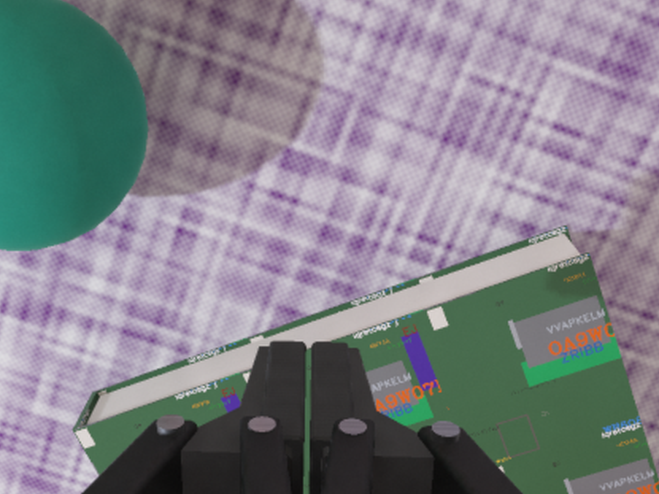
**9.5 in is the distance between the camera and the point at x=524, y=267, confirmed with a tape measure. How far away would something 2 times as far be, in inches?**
19

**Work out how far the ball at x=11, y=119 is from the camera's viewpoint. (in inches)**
6.9

